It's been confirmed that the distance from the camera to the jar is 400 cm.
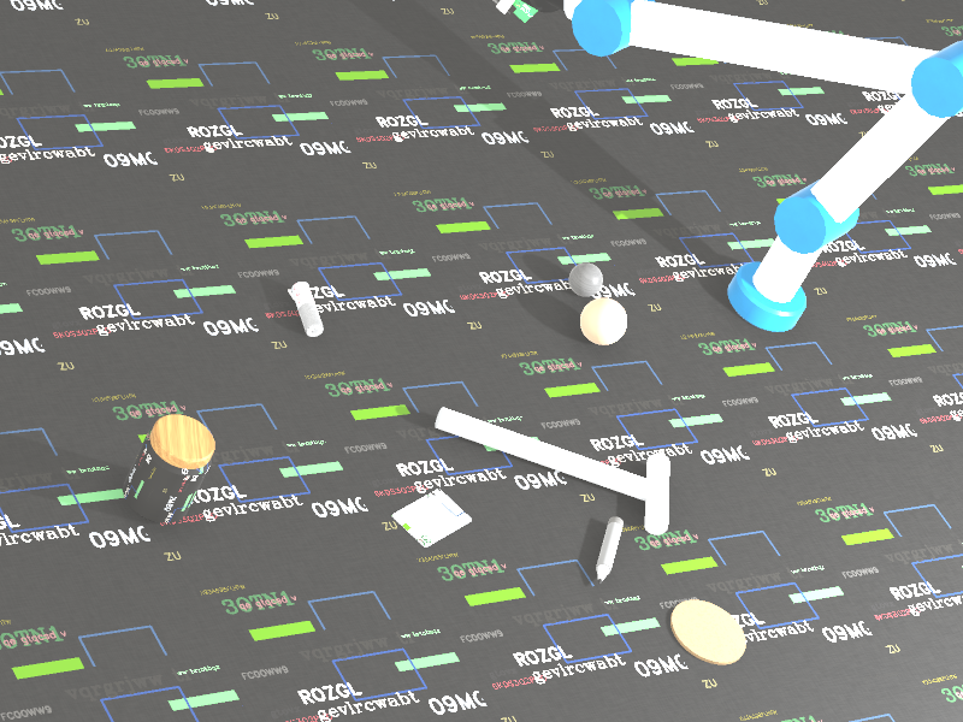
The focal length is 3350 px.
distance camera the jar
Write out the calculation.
Depth: about 400.0 cm (from the question)
So the depth is 400.0 cm.
